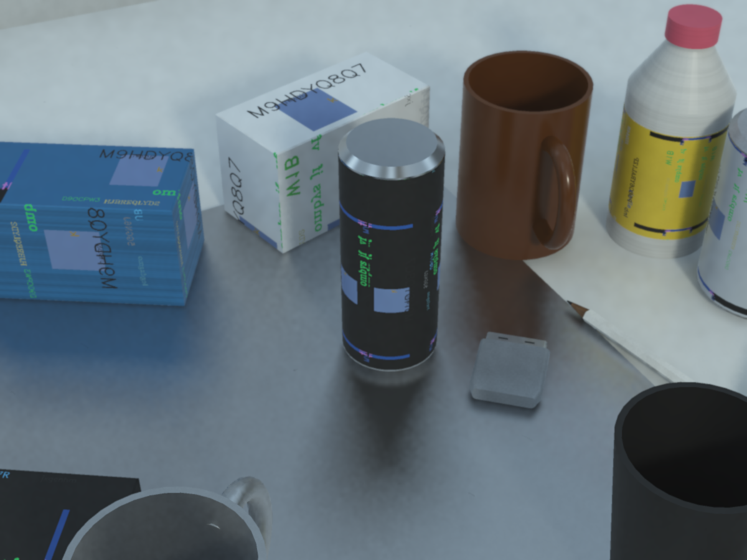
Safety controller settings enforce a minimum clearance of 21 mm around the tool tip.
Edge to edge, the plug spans 38 mm.
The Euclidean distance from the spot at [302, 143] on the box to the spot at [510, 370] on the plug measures 183 mm.
